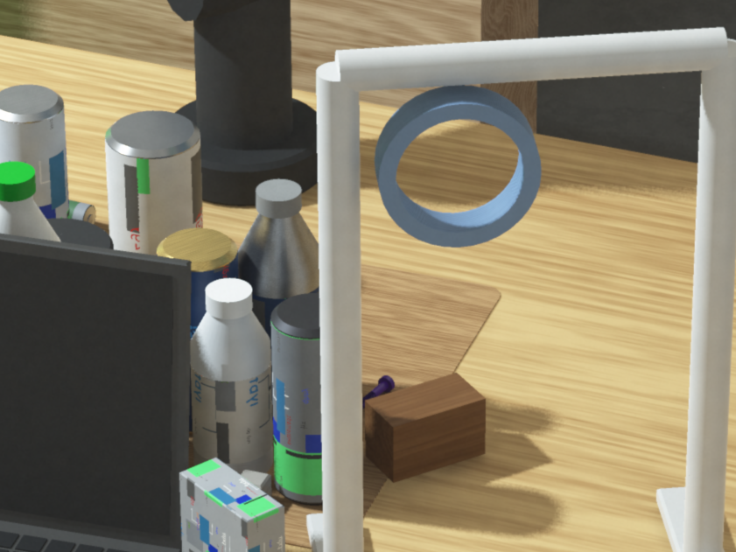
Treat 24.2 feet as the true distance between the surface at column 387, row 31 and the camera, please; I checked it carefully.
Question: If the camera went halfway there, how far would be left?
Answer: That comes to 12.1 feet.

